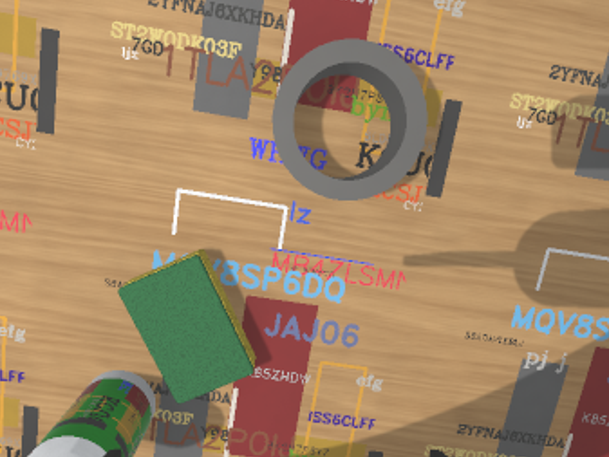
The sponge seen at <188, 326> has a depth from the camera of 359 mm.
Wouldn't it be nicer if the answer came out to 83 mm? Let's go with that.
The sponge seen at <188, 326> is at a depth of 359 mm.
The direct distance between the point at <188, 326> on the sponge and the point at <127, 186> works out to 118 mm.
